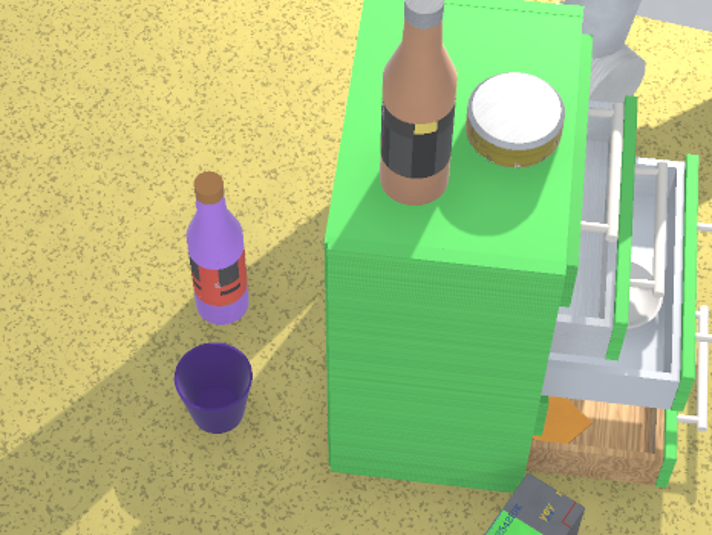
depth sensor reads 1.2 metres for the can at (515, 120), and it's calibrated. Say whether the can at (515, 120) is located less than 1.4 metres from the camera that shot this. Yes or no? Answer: yes
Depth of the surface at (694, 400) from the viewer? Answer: about 1.5 metres
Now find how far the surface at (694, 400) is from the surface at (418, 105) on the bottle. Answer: about 0.5 metres
